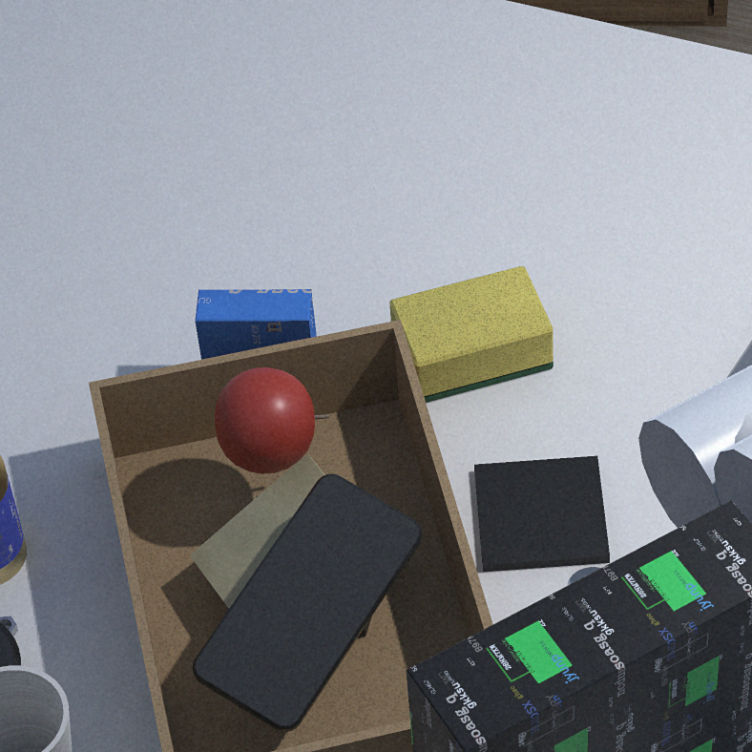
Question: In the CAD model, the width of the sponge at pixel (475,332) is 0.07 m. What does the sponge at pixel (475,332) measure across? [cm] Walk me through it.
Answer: Physical span ≈ 7.0 cm (given)
Answer: 7.0 cm
